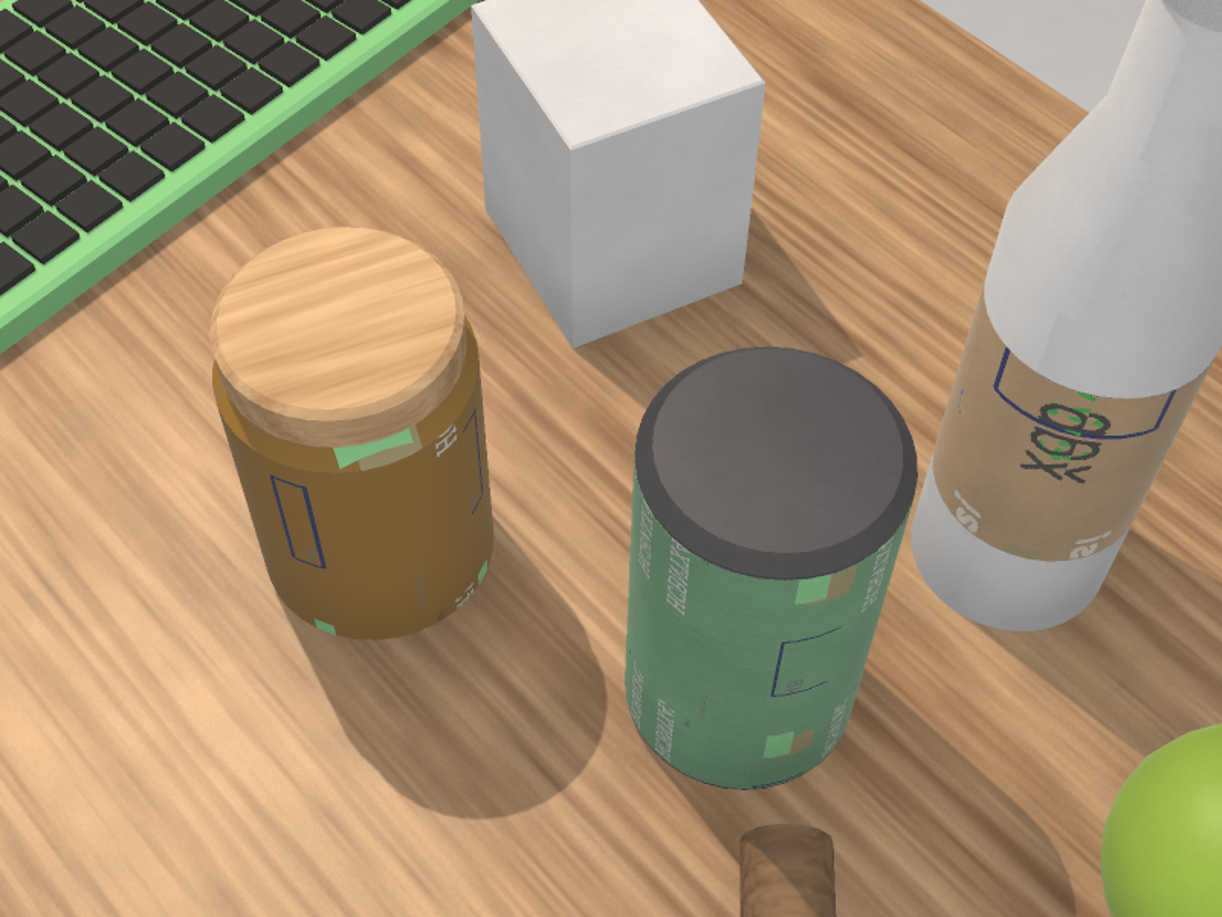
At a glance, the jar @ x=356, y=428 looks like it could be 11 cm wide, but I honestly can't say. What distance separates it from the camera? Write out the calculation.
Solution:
True span ≈ 6.7 cm
Endpoints: (237, 469), (482, 395)
Apparent span = √((482 - 237)² + (469 - 395)²) = 256 px
Focal length ≈ 1640 px
Depth = focal length · true span / apparent span = 1640 · 6.7 / 256 = 42.9 cm
